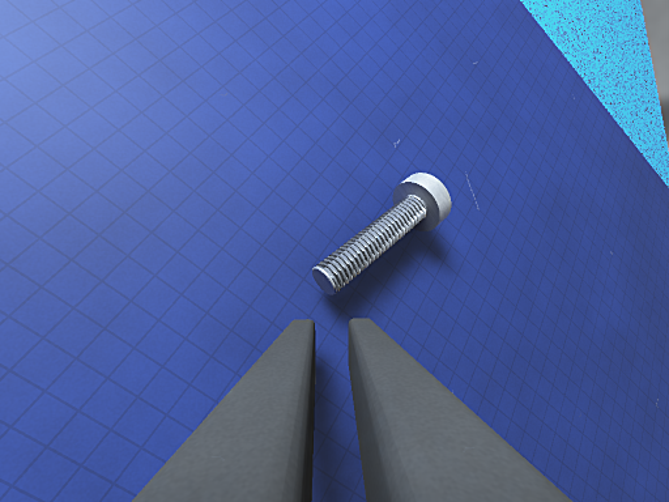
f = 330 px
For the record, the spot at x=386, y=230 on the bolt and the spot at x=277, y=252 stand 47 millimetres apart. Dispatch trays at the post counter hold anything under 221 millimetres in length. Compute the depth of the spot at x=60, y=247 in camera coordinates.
approx. 110 millimetres

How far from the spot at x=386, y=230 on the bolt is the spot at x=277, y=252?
47 millimetres

